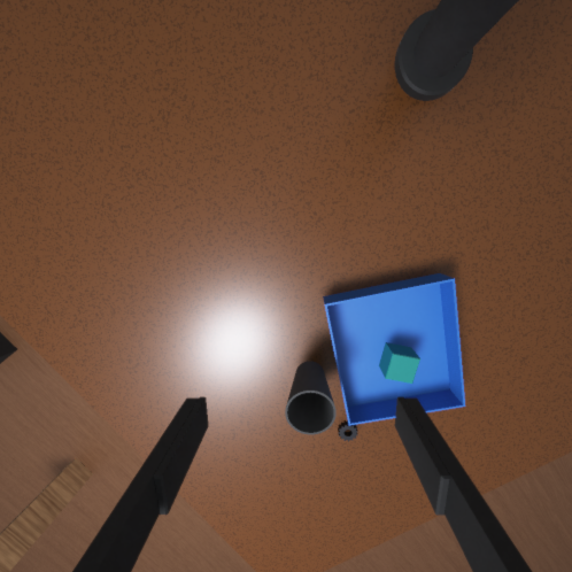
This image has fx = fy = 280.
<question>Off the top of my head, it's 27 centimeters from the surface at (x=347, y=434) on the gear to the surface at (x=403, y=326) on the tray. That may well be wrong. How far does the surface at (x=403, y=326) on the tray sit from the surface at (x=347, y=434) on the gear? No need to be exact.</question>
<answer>22 centimeters.</answer>
